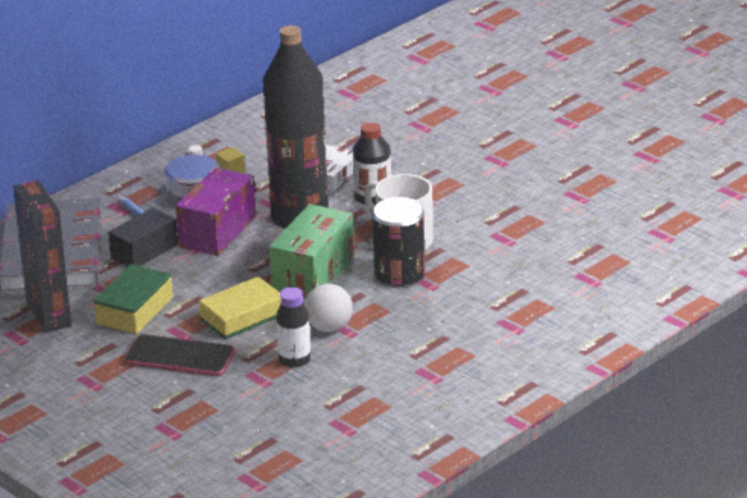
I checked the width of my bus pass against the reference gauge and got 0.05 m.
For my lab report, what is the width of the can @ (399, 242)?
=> 0.07 m
